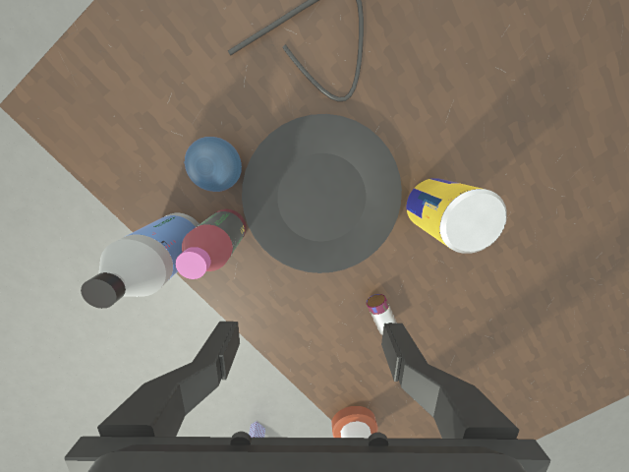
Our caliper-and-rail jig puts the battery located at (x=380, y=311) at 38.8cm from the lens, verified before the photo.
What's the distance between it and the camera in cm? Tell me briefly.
That's 38.8cm.
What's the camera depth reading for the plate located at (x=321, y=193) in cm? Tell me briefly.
The camera is 35.6cm from the plate located at (x=321, y=193).
